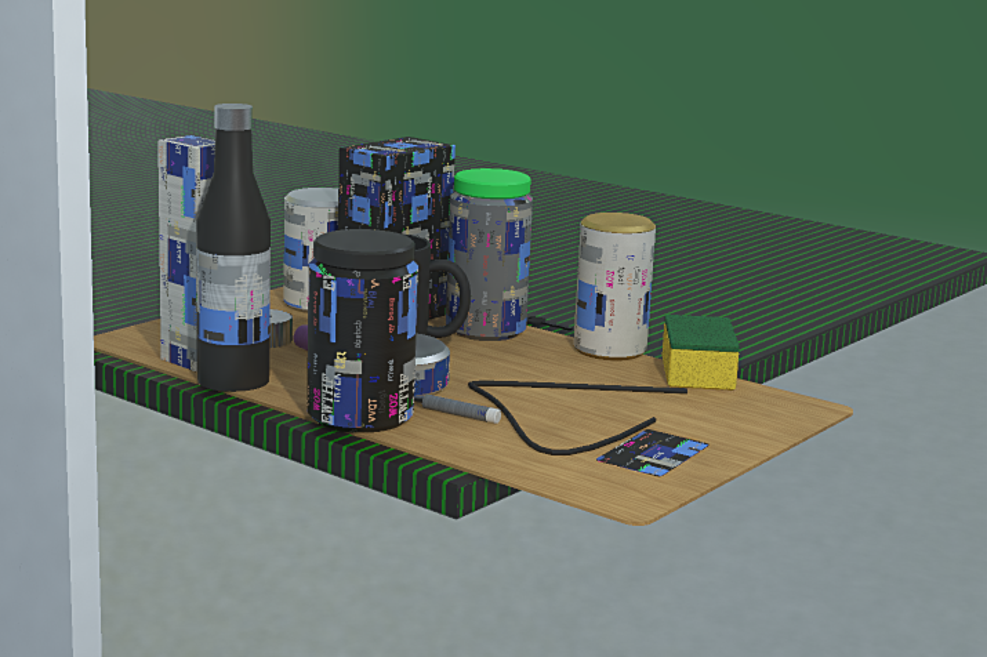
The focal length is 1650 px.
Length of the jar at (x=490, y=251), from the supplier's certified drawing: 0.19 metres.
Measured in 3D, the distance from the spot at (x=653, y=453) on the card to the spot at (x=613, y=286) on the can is 0.29 metres.
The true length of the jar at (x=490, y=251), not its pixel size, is 0.19 metres.
